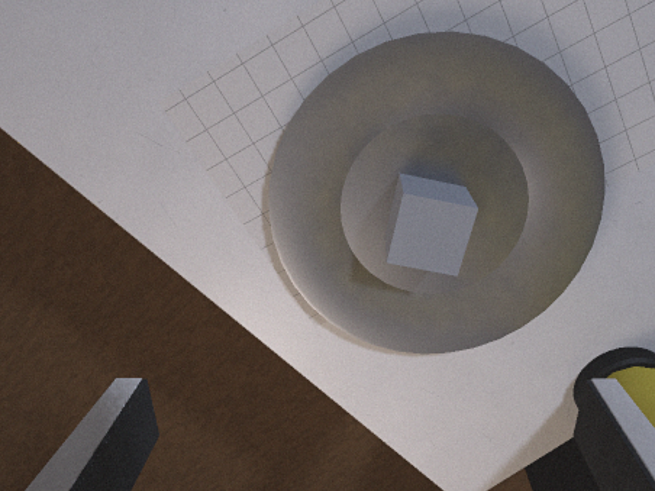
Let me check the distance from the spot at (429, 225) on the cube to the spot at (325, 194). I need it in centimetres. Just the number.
9
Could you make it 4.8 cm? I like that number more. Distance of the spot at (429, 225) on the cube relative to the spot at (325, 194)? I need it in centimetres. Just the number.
9
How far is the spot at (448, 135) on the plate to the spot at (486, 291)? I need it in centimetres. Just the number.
13.5
